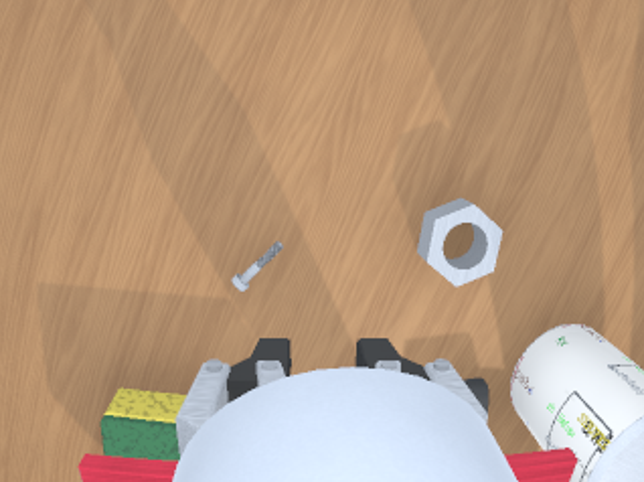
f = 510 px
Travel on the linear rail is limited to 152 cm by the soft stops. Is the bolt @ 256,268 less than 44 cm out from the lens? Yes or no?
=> yes
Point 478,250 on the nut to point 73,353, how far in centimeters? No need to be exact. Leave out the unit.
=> 24
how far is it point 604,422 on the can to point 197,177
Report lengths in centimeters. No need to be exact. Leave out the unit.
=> 24
